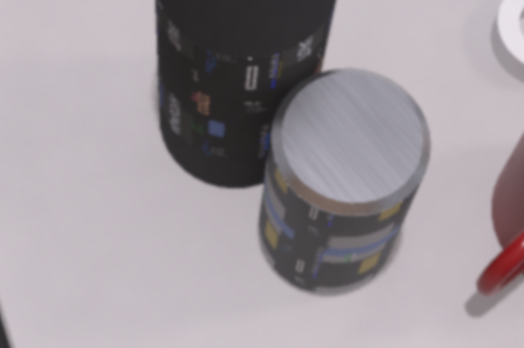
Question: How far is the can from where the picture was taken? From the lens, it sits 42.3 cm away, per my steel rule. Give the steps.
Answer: Distance ≈ 42.3 cm (your figure)
Answer: 42.3 cm
